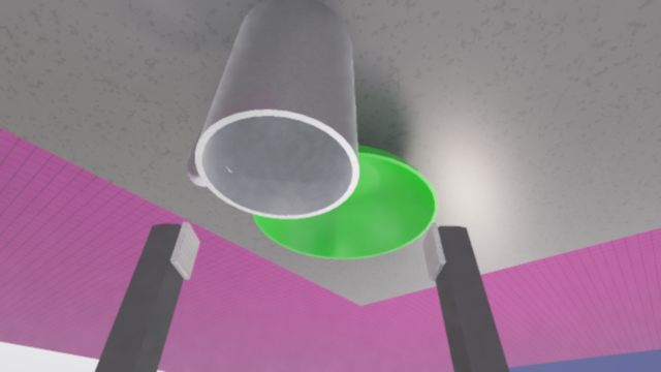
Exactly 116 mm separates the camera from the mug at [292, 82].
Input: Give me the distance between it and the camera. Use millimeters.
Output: The answer is 116 mm.
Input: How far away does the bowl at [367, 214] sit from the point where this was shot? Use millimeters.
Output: It's 287 mm away.
